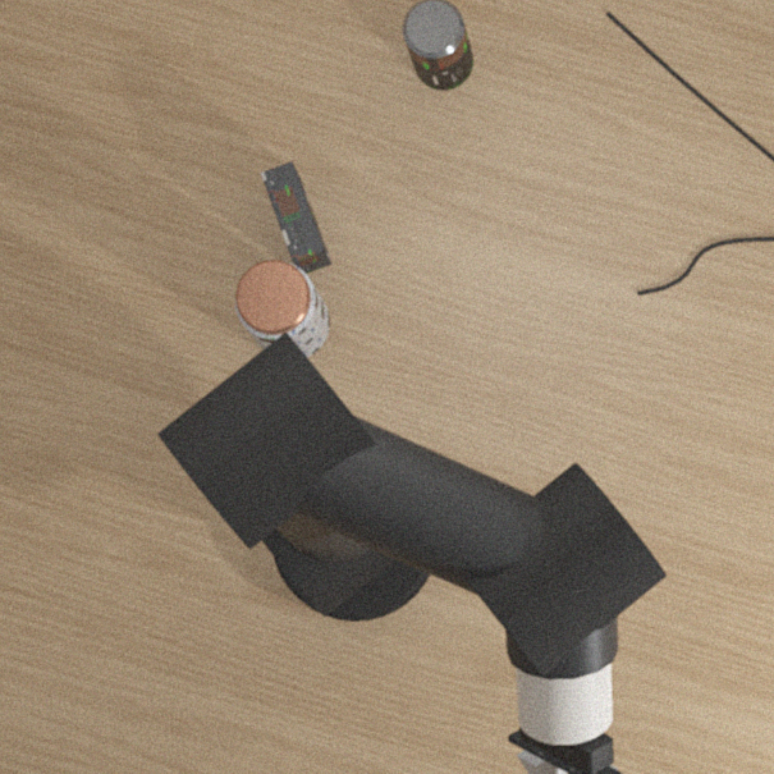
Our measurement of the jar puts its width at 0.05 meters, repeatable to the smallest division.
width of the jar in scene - 0.05 meters.
